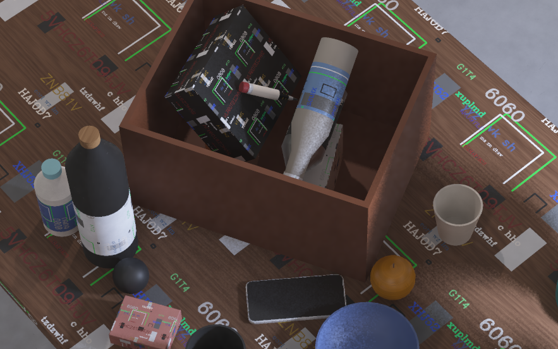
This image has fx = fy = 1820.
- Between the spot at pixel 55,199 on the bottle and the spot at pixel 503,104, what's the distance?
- Just about 0.76m.
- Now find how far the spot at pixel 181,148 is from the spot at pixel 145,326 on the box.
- Roughly 0.28m.
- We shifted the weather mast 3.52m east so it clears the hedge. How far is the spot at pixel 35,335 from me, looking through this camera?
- Its depth is about 3.76m.
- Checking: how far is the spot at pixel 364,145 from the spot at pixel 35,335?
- approx 1.09m
